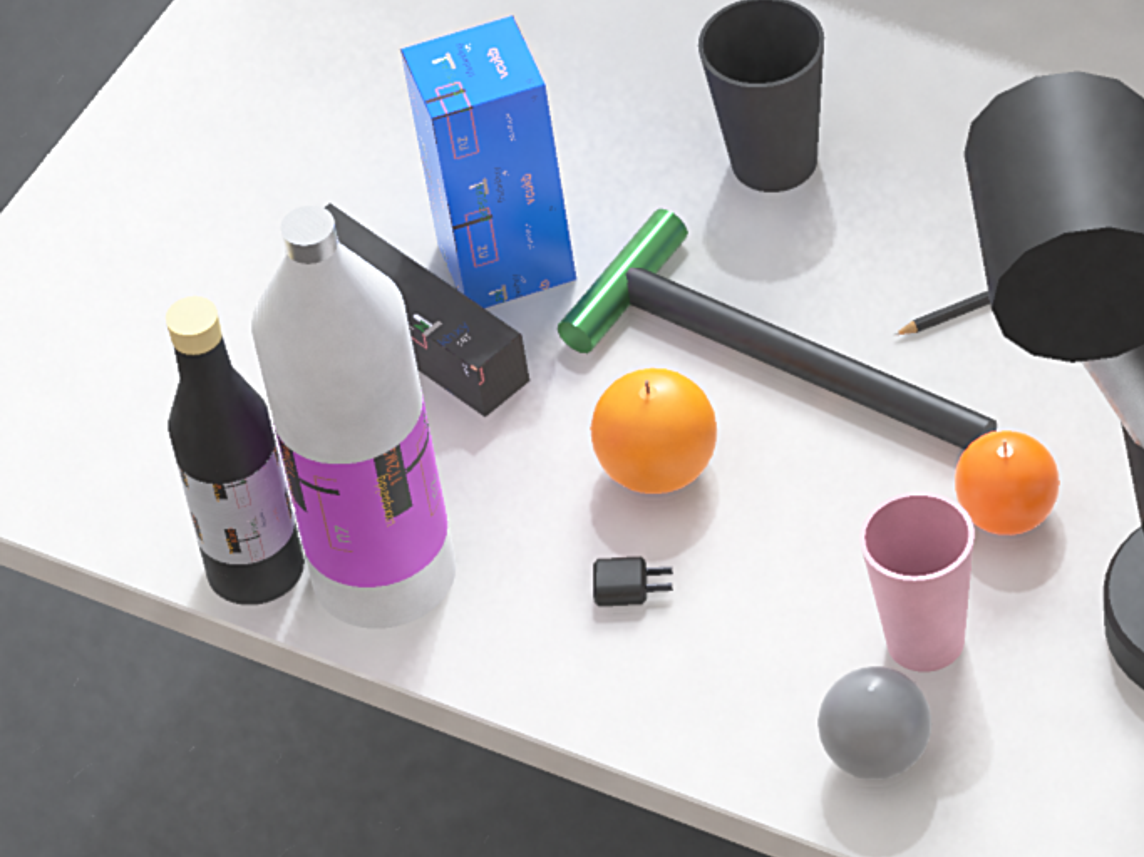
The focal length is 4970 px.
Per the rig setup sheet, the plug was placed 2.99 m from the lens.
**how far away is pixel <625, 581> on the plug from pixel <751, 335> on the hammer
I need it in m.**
The segment joining pixel <751, 335> on the hammer and pixel <625, 581> on the plug has a length of 0.2 m.

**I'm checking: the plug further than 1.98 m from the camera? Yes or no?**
yes

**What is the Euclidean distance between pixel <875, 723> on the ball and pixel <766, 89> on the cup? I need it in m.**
The straight-line distance between pixel <875, 723> on the ball and pixel <766, 89> on the cup is 0.47 m.

